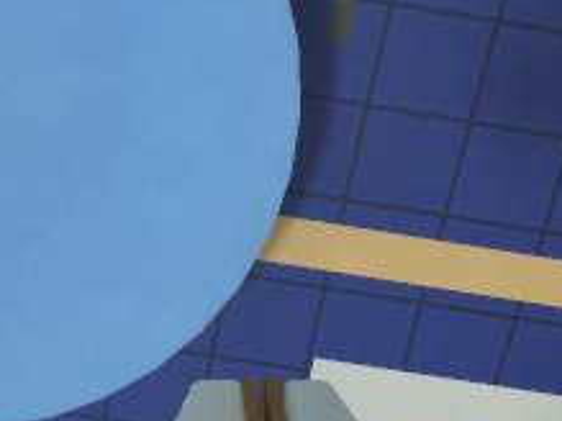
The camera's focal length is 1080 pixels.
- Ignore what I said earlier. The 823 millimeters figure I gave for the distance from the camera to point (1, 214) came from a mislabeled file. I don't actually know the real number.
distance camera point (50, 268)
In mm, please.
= 270
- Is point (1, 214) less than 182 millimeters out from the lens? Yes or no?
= no
